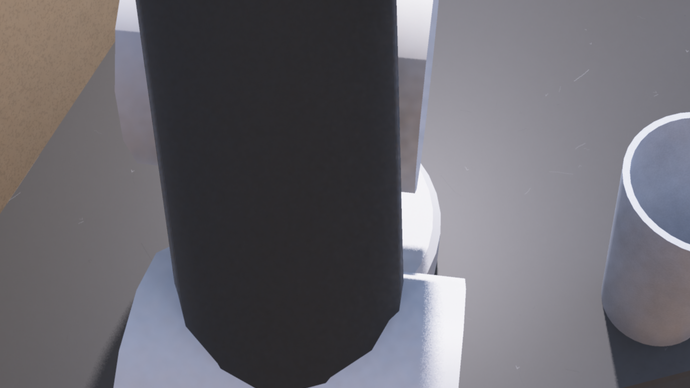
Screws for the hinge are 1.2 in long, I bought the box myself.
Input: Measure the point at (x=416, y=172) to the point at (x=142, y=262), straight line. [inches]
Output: 8
